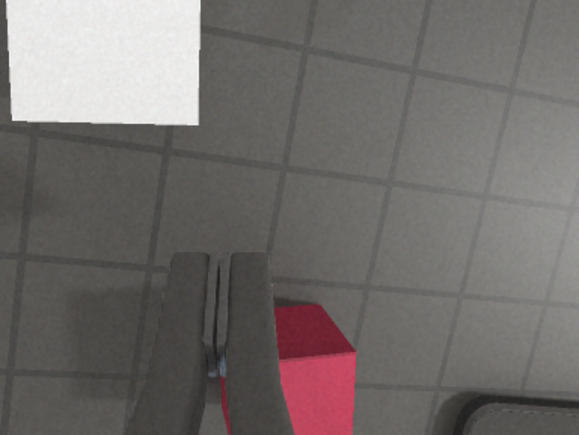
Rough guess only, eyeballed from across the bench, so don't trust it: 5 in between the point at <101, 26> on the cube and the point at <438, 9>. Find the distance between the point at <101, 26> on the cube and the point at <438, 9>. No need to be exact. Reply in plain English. Roughly 4 in in a straight line.
